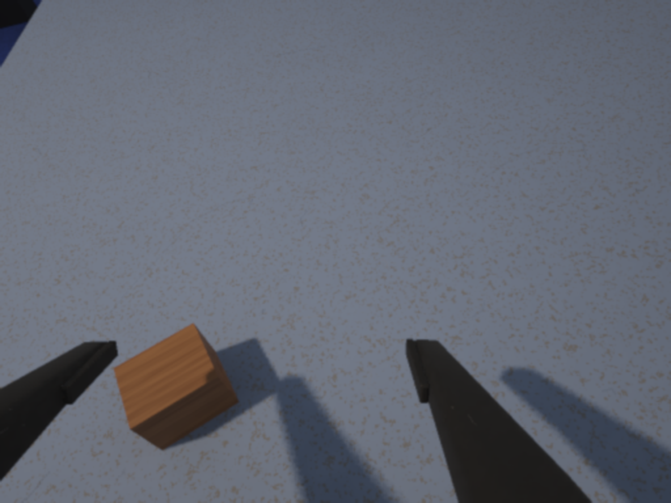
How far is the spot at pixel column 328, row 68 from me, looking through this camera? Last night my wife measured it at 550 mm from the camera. Relative to the camera, the spot at pixel column 328, row 68 sits at a depth of 550 mm.
